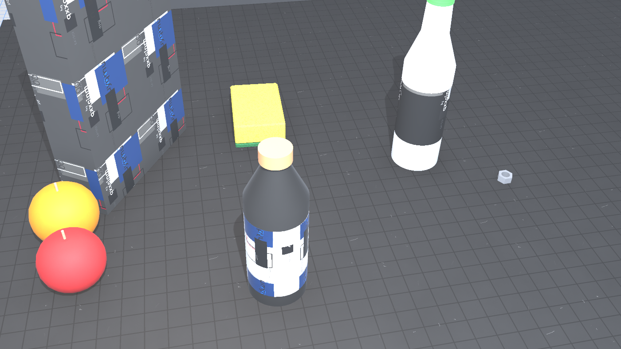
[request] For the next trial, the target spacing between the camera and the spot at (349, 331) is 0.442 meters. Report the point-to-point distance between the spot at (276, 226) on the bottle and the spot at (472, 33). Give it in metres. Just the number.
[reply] 0.686
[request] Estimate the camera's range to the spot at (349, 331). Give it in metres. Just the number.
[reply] 0.589
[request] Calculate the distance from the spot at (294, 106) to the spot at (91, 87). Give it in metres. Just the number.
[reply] 0.332
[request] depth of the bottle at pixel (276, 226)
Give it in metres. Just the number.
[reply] 0.539
